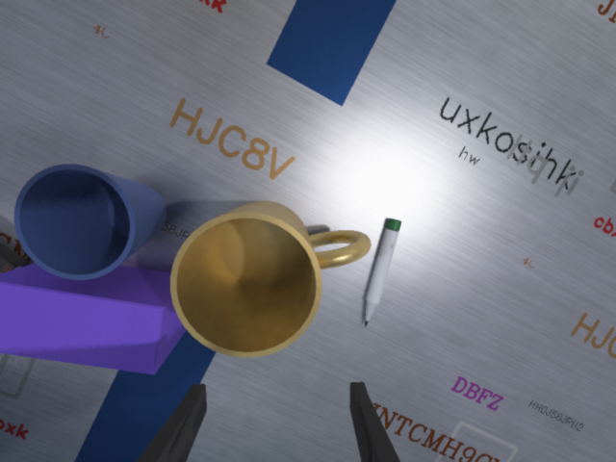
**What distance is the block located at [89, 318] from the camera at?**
About 20.6 centimetres

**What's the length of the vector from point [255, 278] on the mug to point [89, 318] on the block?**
About 11.5 centimetres

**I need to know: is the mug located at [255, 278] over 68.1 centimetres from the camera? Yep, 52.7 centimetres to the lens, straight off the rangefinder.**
No

